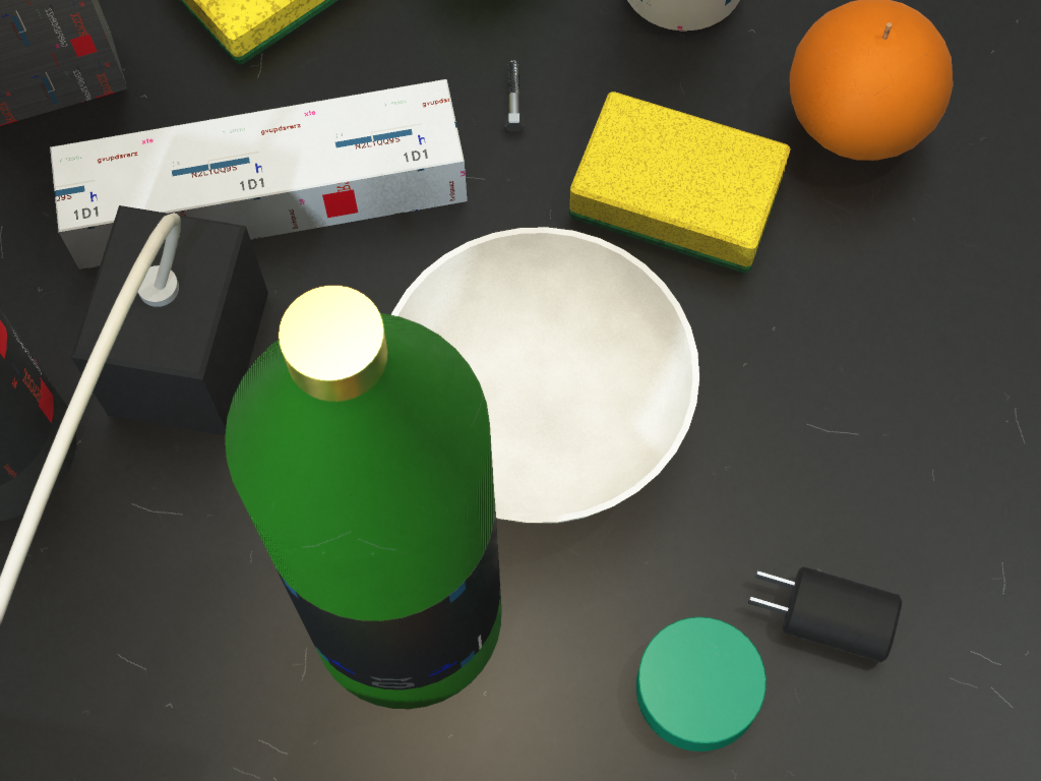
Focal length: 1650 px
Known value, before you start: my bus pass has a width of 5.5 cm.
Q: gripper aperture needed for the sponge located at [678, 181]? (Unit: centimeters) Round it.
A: 7
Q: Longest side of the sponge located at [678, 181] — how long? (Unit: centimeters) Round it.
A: 10
